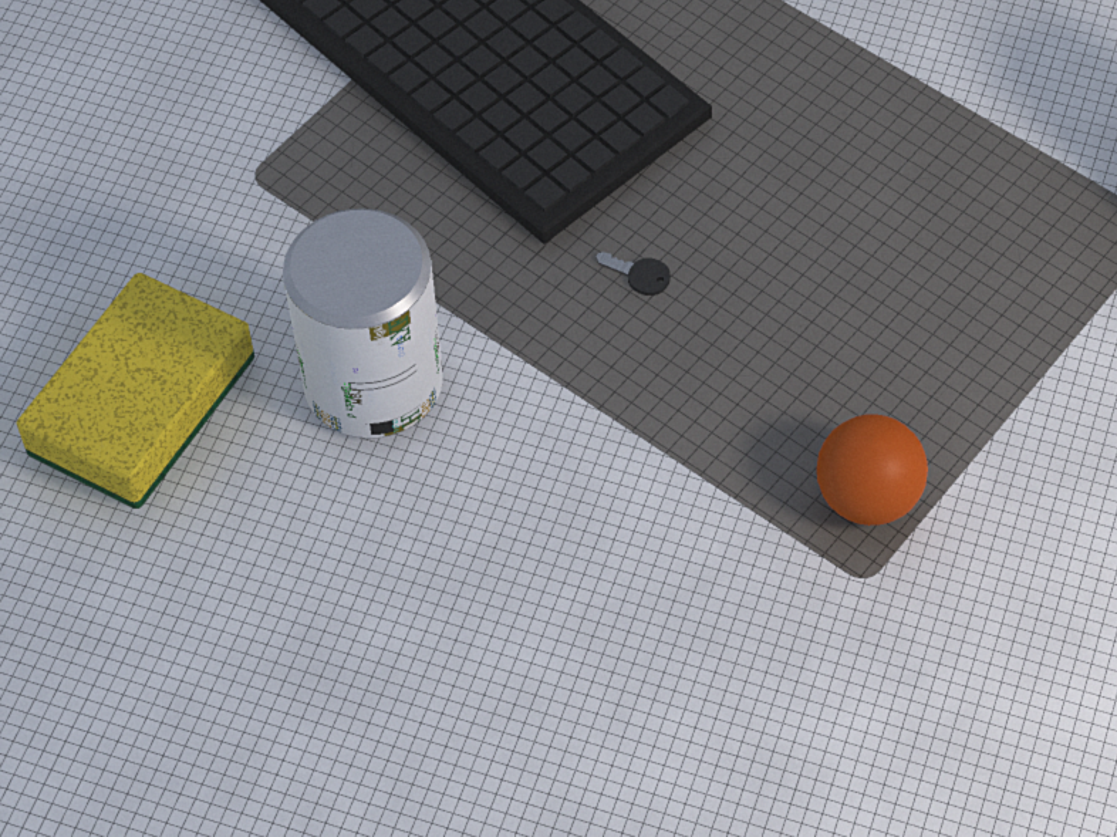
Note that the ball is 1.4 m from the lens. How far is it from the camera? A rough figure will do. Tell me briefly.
In camera coordinates, the ball has a depth of 1.4 m.

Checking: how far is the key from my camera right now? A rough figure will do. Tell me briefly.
The z-distance from the camera to the key is 1.5 m.

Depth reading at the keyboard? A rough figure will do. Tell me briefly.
The camera is separated from the keyboard by 1.6 m.

